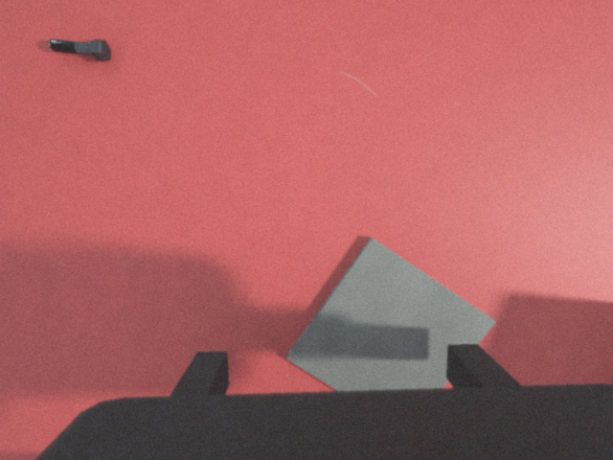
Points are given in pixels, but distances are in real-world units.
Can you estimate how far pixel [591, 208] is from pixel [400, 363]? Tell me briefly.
roughly 9.2 cm
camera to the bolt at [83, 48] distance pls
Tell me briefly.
10.9 cm or so.
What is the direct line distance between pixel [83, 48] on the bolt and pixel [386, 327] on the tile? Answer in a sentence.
I get 14.6 cm.
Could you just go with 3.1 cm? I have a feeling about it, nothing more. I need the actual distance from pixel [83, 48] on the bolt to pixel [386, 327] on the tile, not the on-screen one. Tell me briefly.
roughly 14.6 cm
